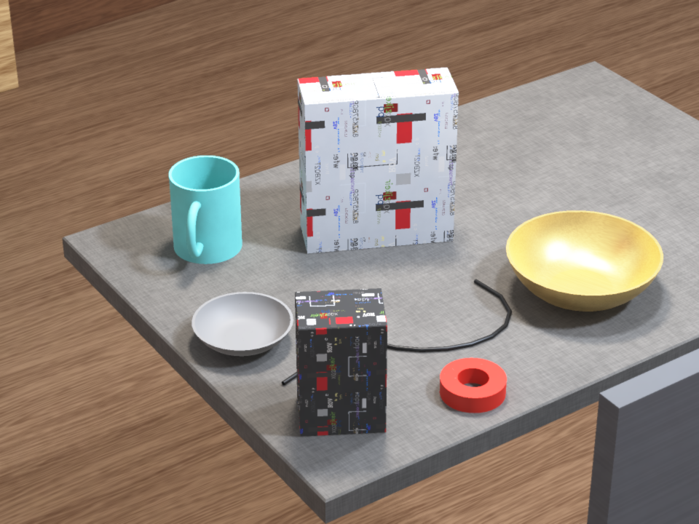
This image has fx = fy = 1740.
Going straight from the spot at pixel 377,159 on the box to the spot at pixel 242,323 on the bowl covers 0.8 ft.
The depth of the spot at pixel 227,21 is 15.3 ft.
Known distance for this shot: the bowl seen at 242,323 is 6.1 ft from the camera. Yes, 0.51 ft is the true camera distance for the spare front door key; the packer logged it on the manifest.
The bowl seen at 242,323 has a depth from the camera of 6.1 ft.
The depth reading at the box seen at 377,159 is 6.3 ft.
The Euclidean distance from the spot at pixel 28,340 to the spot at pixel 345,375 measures 6.2 ft.
